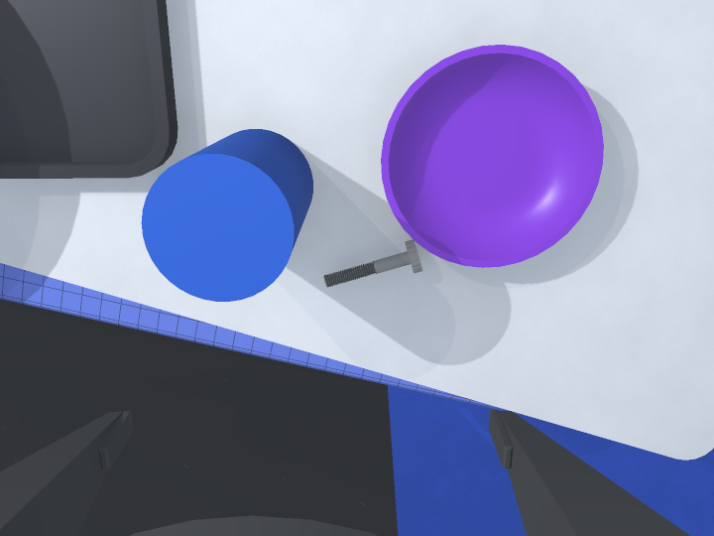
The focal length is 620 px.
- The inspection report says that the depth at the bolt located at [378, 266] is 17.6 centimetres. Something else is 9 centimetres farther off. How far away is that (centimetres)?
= 26.6
